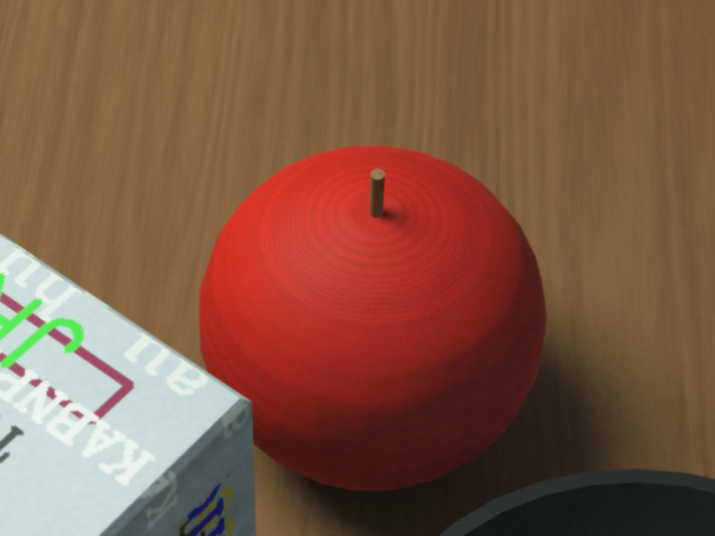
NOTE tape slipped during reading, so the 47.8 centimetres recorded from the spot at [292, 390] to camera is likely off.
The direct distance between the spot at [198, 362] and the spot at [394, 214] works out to 7.3 centimetres.
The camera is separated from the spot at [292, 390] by 36.5 centimetres.
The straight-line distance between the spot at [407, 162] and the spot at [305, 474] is 6.1 centimetres.
